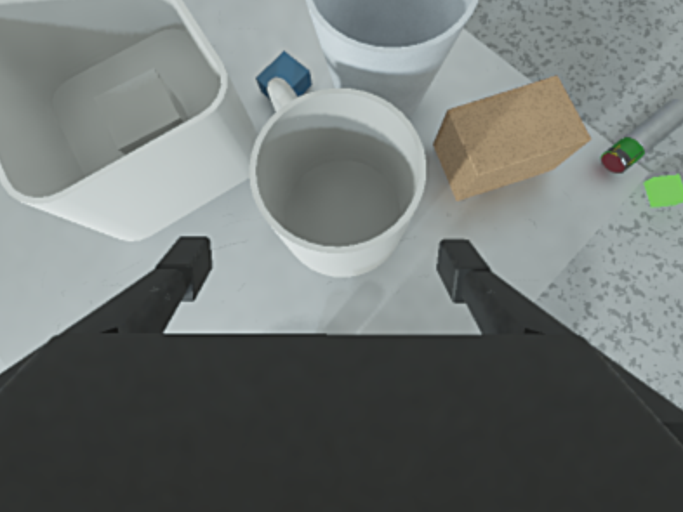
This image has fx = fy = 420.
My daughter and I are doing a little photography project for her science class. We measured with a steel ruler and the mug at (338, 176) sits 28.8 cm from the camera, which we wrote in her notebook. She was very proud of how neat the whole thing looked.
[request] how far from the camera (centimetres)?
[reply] 28.8 cm.
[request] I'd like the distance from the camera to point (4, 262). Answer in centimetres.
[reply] 29 cm.
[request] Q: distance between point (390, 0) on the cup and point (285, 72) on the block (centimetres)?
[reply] 8.5 cm
